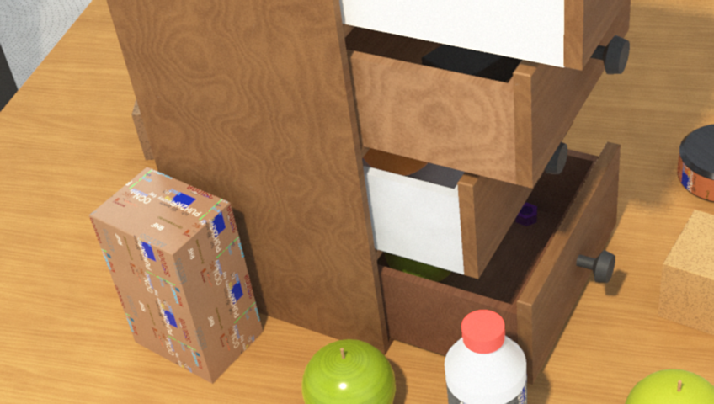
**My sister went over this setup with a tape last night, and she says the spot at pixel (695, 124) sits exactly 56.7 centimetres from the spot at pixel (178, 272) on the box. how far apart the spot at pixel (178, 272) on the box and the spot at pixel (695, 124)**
56.7 centimetres.

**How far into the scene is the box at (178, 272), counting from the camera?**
Approx. 86.8 centimetres.

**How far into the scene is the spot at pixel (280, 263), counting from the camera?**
Approx. 94.6 centimetres.

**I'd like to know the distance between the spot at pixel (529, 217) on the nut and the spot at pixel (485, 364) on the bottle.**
Approx. 26.9 centimetres.

